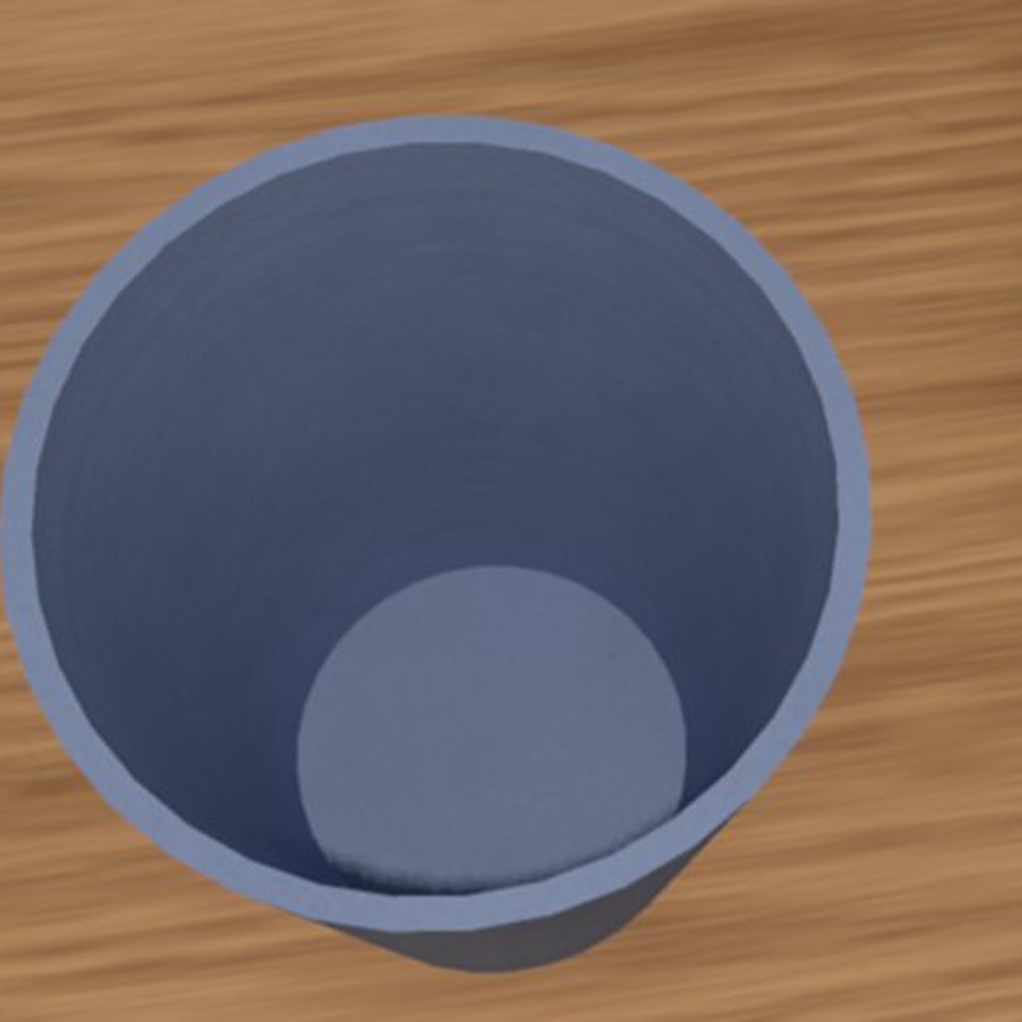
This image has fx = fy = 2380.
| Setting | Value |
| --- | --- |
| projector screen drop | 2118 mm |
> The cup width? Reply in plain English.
The width of the cup is 80 mm.
